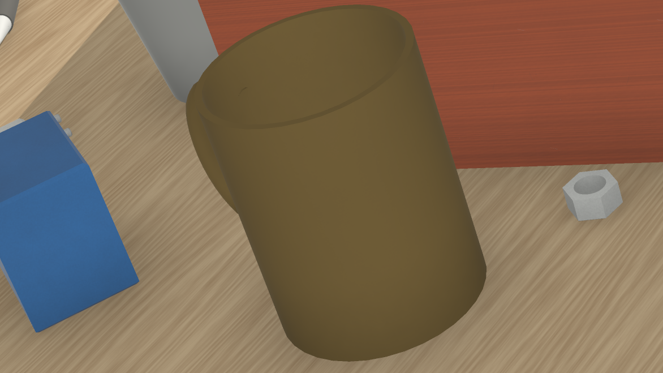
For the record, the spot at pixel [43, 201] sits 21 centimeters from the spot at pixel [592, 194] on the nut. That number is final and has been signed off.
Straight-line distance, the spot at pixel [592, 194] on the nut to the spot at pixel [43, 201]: 21 centimeters.
